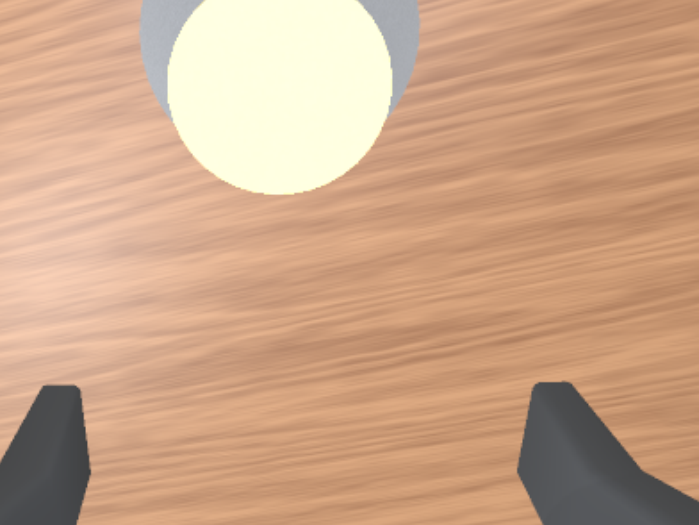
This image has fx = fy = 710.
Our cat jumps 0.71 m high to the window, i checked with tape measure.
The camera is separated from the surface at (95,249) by 0.252 m.
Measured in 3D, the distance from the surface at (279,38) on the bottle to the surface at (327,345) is 0.198 m.
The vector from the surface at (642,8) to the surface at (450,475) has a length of 0.192 m.
